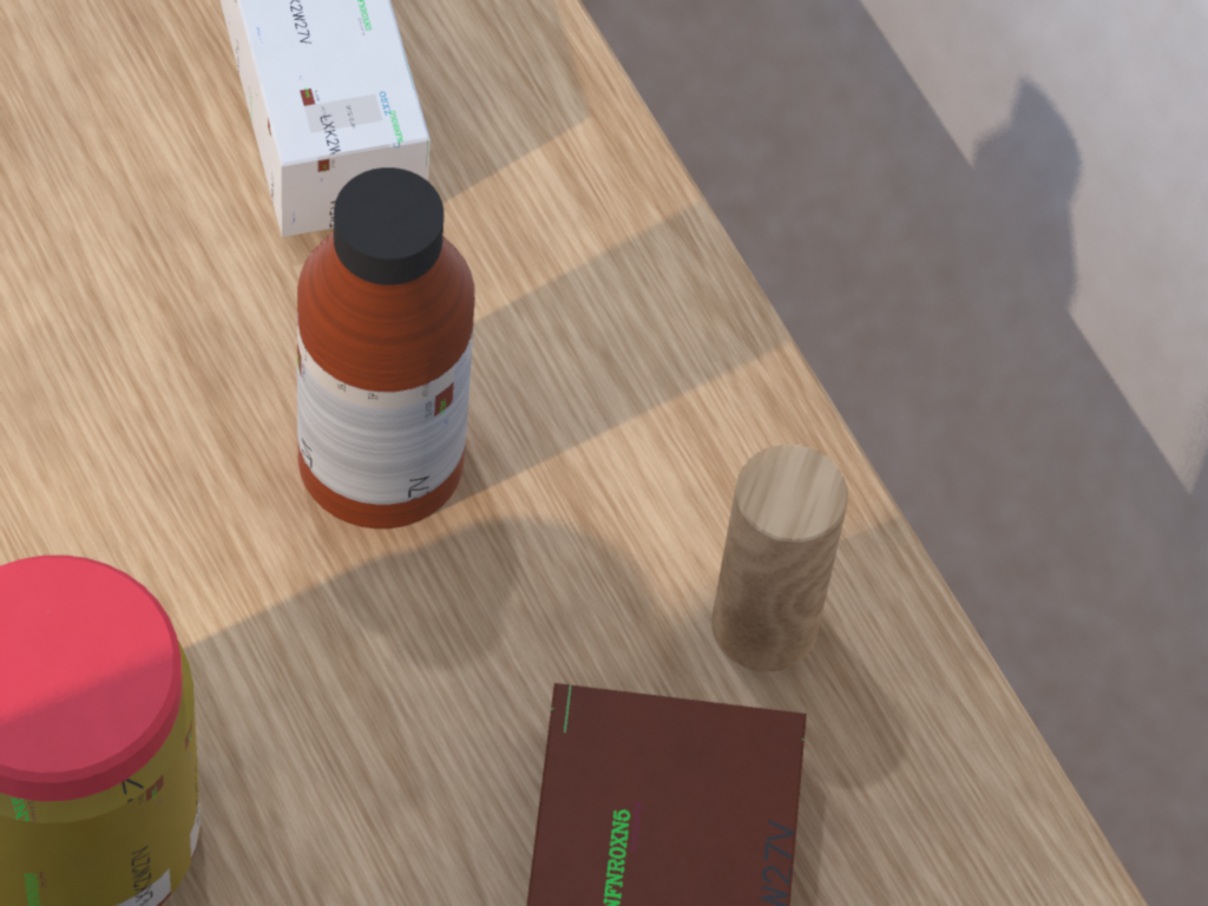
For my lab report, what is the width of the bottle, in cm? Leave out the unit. 4.9
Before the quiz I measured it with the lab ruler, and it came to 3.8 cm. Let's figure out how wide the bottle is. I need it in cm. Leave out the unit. 3.8
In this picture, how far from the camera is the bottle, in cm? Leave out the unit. 88.1
